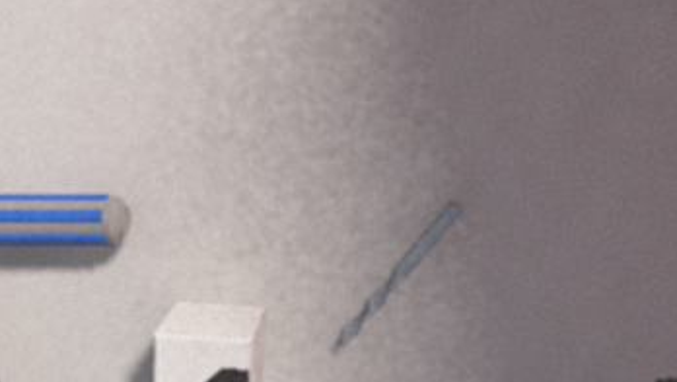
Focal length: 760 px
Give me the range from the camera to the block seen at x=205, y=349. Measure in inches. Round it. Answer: I'd say 9 in.
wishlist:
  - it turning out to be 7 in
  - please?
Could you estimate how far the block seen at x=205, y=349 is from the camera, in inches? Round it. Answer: Somewhere near 9 in.
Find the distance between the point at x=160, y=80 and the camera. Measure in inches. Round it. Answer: The depth is 10 in.
